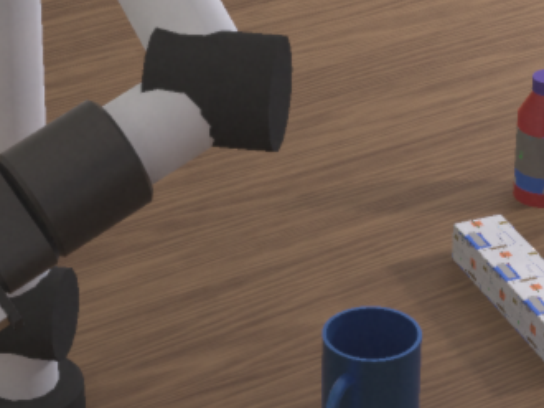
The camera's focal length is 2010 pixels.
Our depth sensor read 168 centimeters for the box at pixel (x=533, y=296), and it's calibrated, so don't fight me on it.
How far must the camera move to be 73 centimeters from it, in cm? 95
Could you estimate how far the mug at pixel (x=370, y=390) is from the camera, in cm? 151
